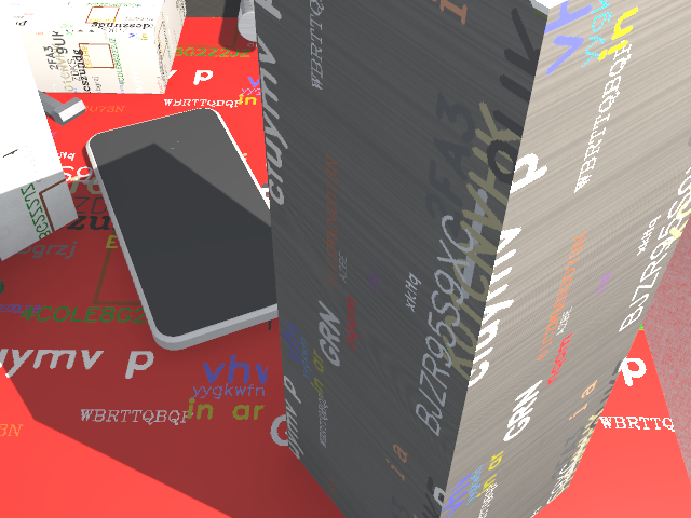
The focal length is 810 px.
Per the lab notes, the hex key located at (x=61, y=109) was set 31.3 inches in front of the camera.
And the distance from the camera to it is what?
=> 31.3 inches
